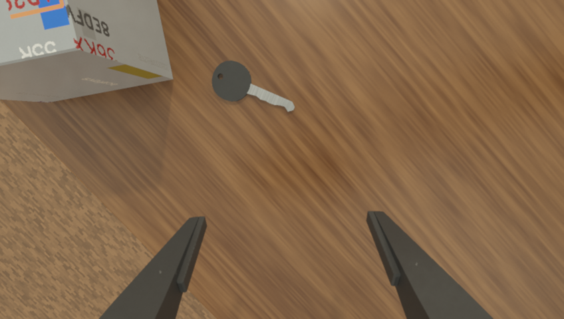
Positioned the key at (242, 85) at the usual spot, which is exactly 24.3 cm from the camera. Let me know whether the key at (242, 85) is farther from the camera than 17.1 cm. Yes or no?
Yes
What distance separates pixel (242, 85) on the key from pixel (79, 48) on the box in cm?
About 12.2 cm
